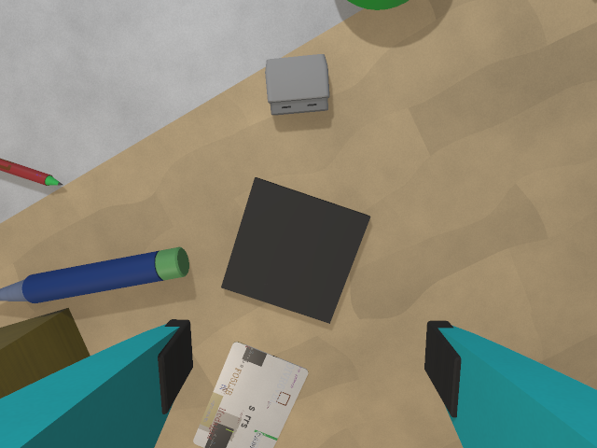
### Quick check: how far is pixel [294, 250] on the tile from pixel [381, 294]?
6.3 cm

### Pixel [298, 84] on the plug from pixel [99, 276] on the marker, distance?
16 cm

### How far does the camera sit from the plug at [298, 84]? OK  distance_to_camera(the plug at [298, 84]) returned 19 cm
19 cm

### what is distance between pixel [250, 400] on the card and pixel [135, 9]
25.2 cm

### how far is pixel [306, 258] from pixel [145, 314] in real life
11.4 cm

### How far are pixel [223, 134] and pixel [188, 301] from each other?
10.9 cm

